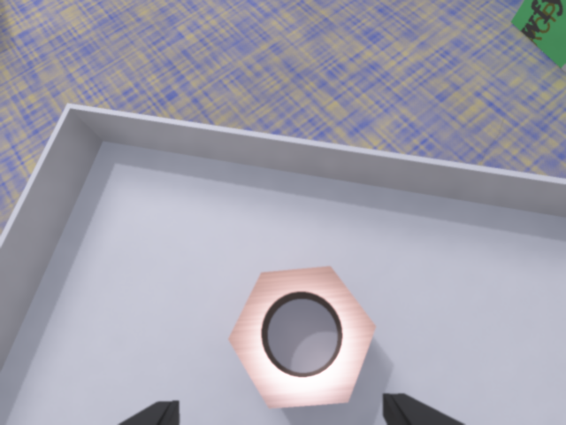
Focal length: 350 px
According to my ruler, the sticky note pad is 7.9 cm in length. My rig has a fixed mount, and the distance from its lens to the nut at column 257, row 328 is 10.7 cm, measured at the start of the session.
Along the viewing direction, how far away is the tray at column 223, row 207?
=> The camera is 14.4 cm from the tray at column 223, row 207.
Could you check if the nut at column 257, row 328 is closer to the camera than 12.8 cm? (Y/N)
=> Y
